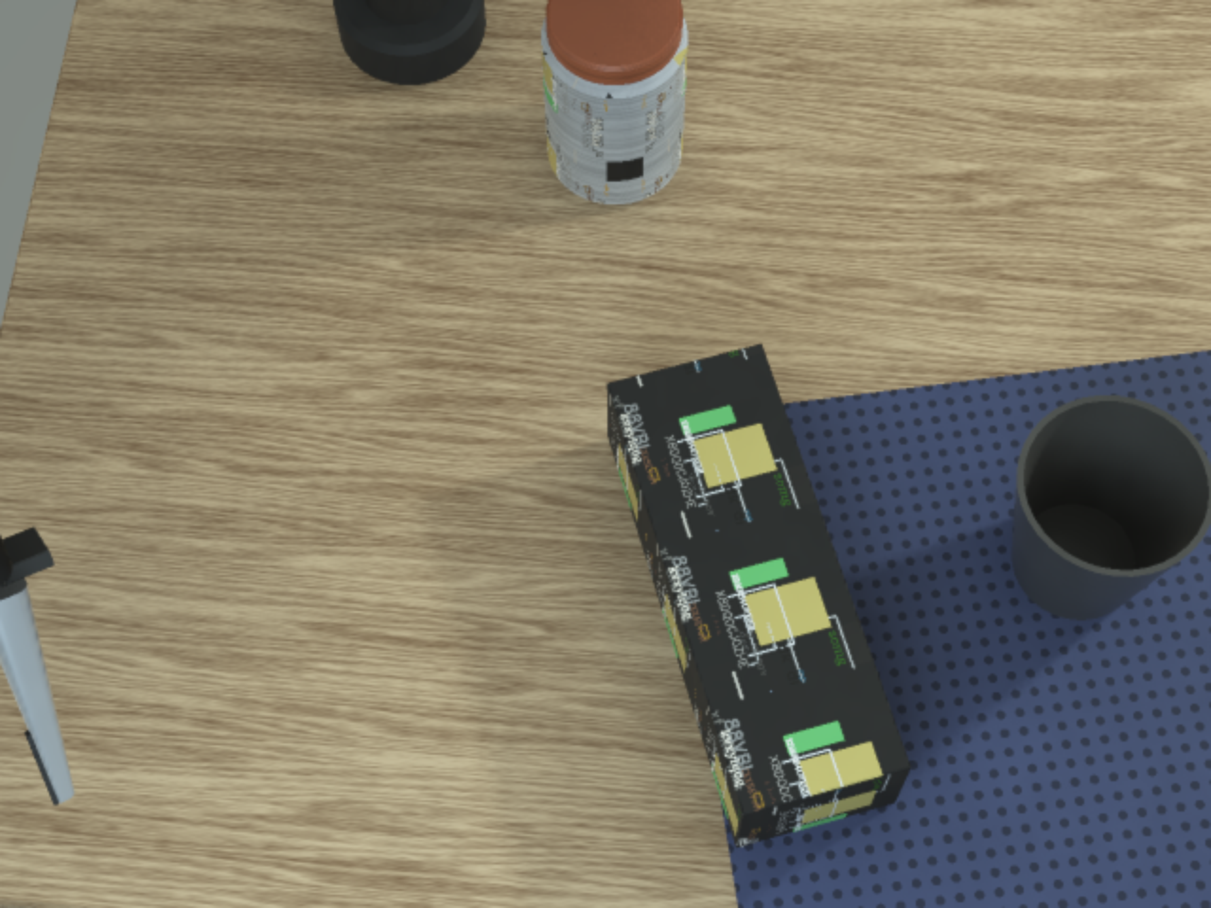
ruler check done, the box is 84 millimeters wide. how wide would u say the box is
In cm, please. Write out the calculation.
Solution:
Real size = 8.4 cm (as stated)
So the width is 8.4 cm.
